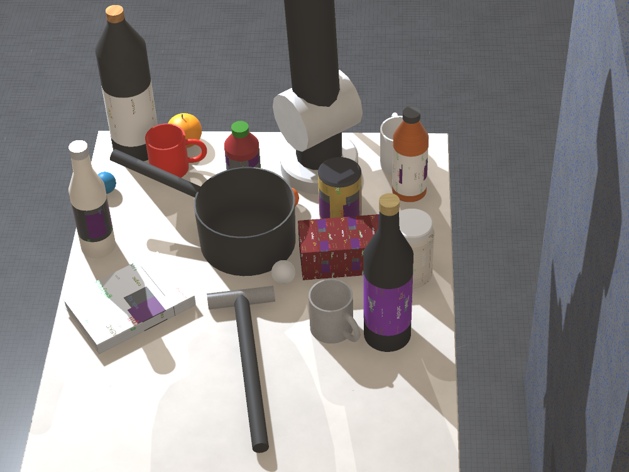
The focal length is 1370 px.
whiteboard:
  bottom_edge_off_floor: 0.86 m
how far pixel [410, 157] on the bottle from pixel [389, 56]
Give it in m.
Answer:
1.6 m.
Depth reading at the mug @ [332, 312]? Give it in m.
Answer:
2.14 m.
